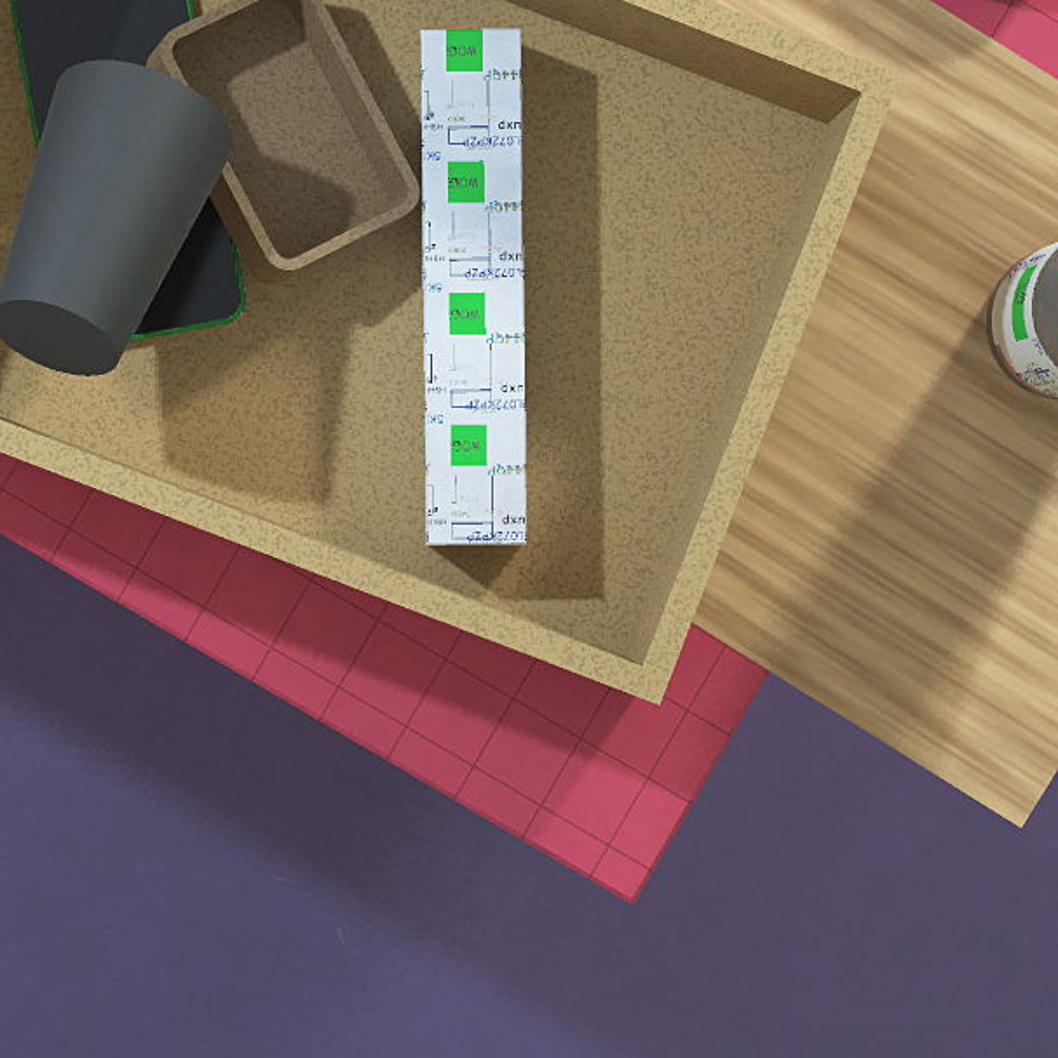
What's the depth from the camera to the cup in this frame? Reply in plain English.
Looks like 144 cm.
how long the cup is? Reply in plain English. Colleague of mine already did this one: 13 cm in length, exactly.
It's 13 cm long.
